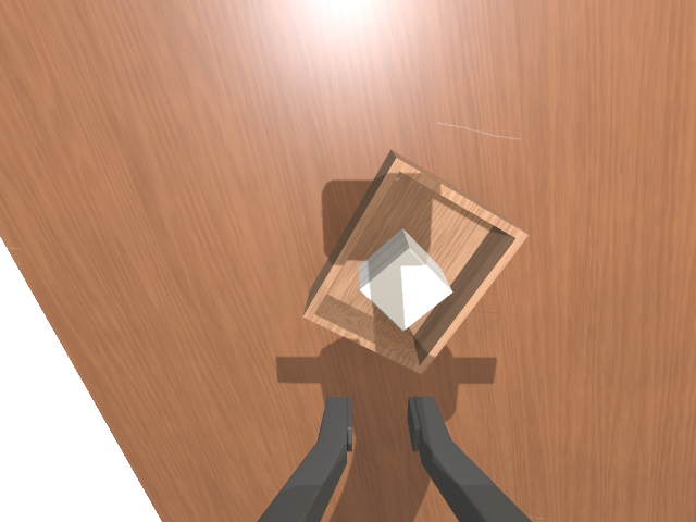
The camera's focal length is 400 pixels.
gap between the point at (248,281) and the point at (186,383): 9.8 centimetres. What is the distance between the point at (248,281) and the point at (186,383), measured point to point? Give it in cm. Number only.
9.8

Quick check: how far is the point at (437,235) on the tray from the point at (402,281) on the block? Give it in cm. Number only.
4.5

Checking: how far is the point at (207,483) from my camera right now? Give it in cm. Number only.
33.2

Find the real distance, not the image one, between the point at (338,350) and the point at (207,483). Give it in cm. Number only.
17

